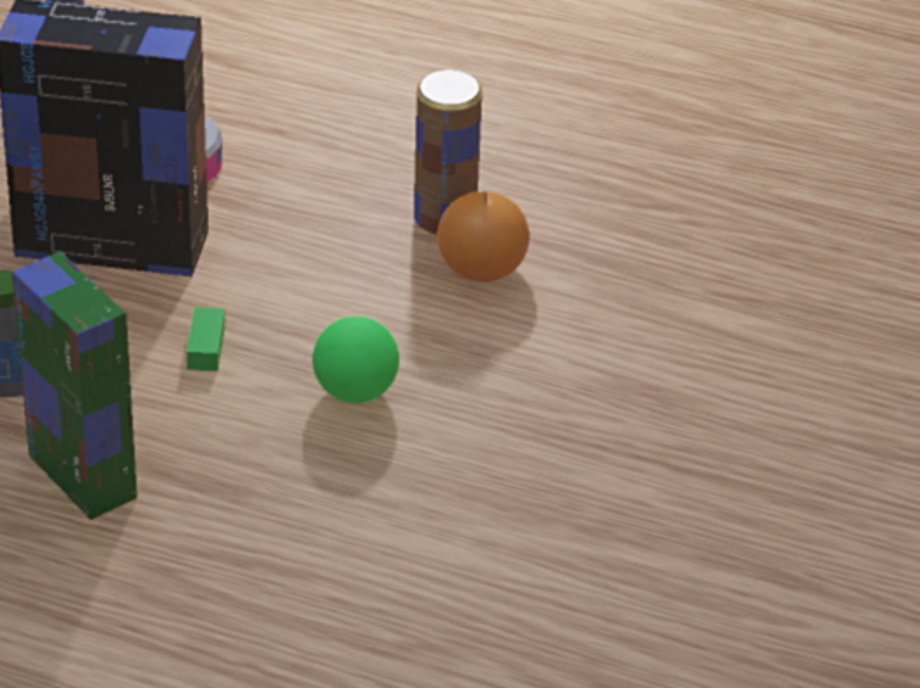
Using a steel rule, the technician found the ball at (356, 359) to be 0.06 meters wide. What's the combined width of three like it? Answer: 0.18 meters
